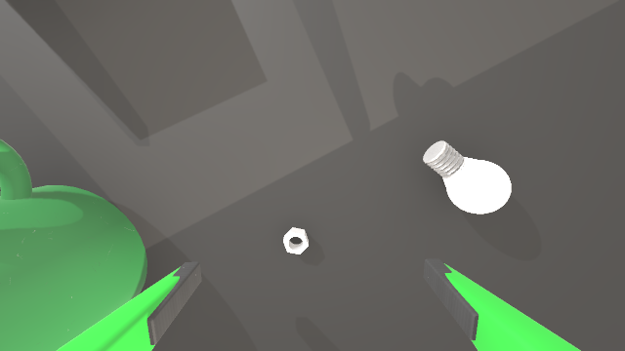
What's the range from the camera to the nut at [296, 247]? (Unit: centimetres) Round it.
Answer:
About 14 centimetres.
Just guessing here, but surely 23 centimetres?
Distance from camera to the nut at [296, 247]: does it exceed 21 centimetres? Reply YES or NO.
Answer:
NO.
